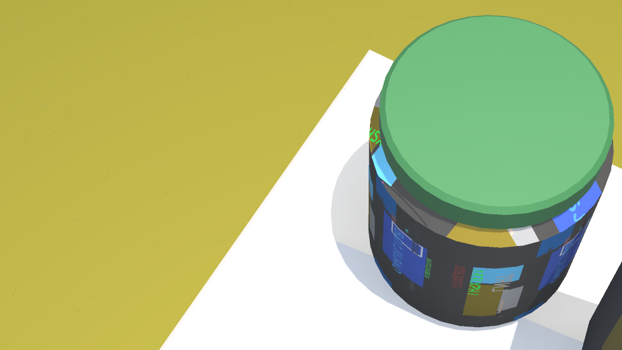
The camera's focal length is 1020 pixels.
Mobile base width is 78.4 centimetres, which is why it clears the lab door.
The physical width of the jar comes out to 8.5 centimetres.
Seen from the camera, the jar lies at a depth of 34 centimetres.
